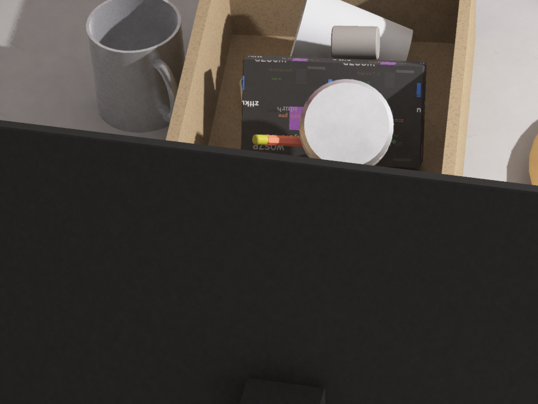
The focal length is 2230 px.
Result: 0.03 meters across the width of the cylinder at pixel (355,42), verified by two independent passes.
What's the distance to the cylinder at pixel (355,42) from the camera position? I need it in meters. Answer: approximately 2.06 m
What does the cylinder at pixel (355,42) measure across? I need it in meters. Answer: 0.03 m
